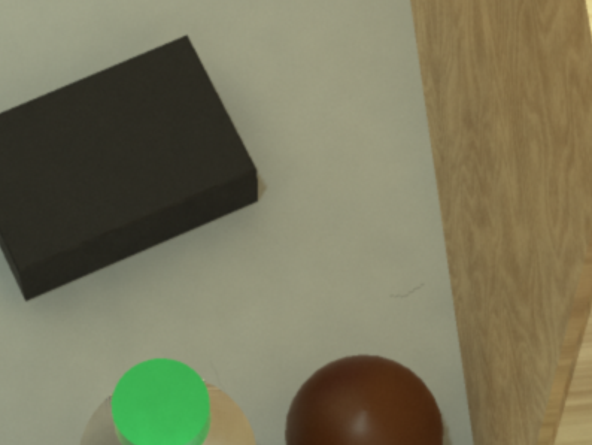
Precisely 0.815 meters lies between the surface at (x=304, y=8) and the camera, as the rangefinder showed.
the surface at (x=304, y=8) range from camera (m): 0.815
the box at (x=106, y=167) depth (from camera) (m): 0.767
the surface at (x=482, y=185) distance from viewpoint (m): 0.674
